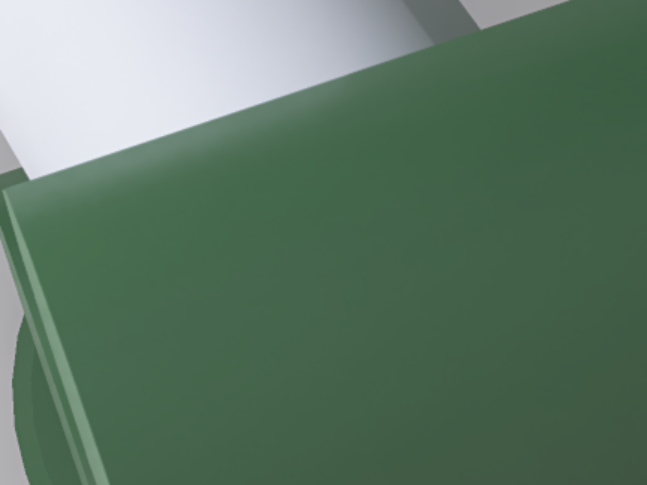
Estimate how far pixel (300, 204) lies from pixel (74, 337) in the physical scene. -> roughly 1.2 in
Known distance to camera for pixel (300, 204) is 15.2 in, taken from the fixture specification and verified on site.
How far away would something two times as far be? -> That comes to 30.4 in.
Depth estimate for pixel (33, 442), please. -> The camera is 25.6 in from pixel (33, 442).
